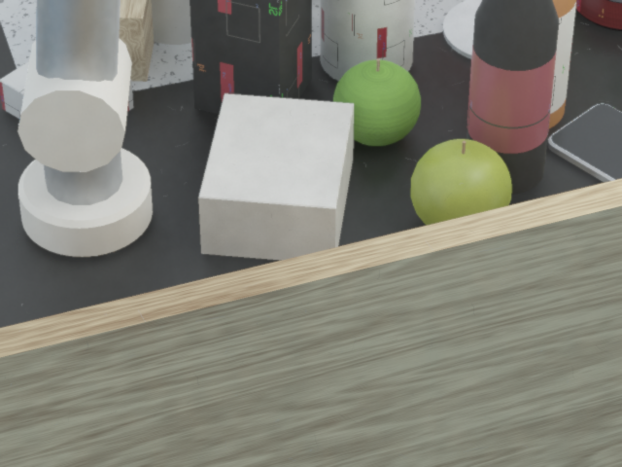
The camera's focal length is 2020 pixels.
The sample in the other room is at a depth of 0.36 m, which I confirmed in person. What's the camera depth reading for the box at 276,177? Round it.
1.44 m
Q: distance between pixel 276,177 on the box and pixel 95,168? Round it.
0.13 m
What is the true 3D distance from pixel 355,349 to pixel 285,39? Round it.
0.49 m
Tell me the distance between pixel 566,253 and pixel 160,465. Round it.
0.24 m
